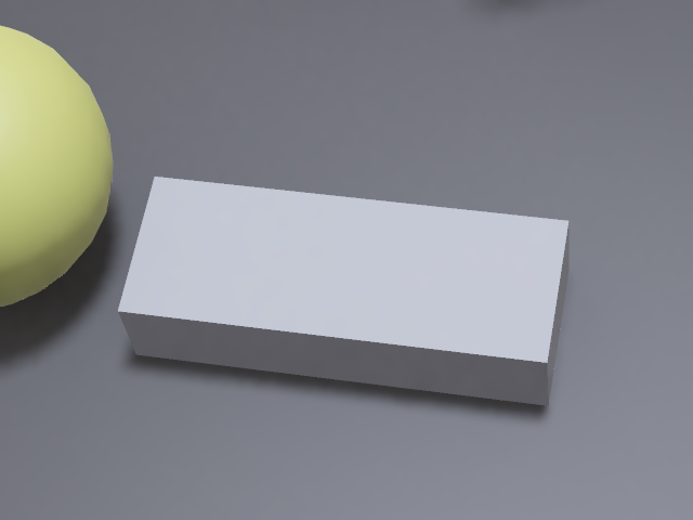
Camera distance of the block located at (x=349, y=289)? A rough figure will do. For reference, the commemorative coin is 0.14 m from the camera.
Approximately 0.49 m
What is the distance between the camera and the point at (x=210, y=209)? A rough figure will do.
Approximately 0.5 m
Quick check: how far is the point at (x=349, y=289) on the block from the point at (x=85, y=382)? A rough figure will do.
Approximately 0.08 m
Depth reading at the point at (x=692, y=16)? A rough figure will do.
Approximately 0.55 m
